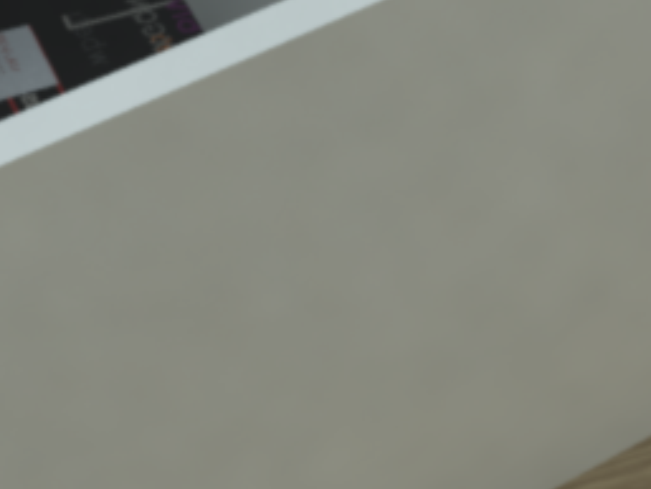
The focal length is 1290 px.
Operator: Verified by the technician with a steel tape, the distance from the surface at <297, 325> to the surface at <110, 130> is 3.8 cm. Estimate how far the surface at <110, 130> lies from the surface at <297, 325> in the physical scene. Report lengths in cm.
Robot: It comes to 3.8 cm.
